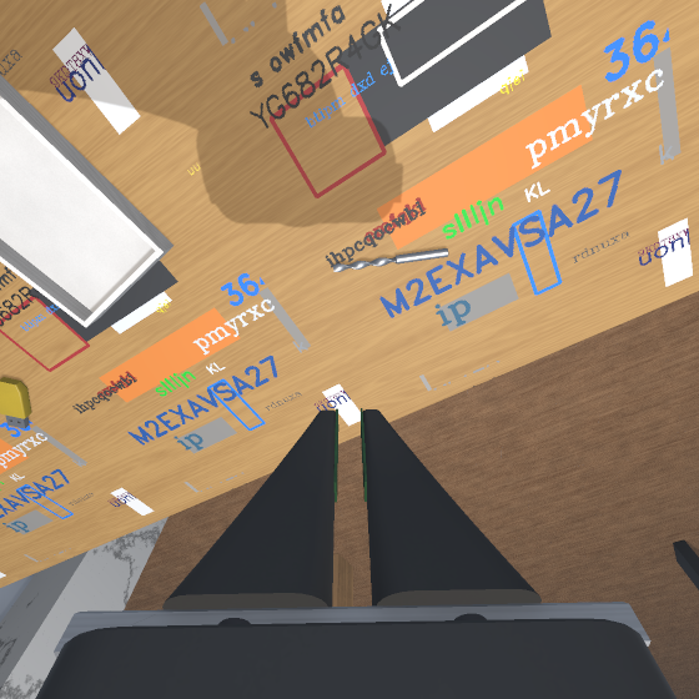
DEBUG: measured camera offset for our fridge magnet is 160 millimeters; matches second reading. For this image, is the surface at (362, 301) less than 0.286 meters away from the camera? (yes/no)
yes
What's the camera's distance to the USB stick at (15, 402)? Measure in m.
0.251
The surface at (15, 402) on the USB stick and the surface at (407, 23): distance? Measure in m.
0.329
